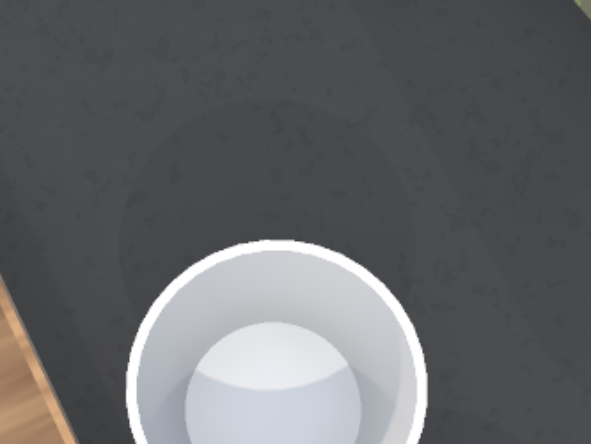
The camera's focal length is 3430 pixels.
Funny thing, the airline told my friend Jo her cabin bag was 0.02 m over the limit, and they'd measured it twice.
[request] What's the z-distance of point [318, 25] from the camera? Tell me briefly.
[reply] I'd say 1.095 m.
